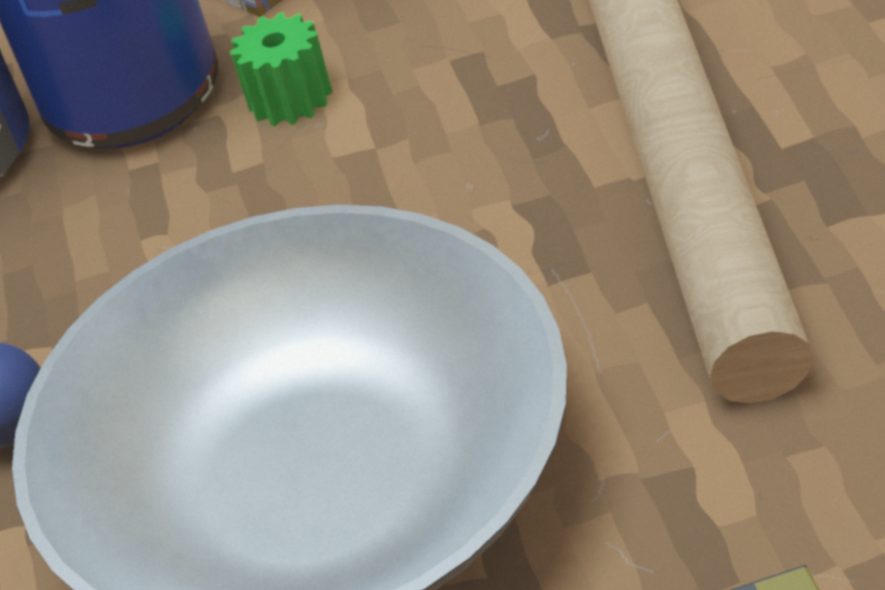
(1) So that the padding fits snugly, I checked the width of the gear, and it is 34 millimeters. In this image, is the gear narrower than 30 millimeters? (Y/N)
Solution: N
